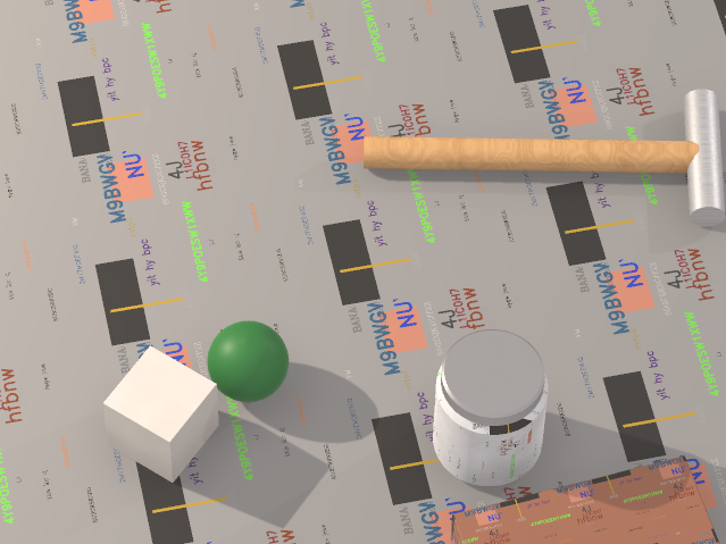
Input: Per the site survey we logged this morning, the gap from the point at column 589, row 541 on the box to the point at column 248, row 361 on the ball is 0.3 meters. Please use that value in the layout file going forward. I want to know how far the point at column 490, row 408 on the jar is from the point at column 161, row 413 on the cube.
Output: It comes to 0.25 meters.
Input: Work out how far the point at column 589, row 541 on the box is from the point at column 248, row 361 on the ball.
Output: 0.3 meters, as you mentioned.
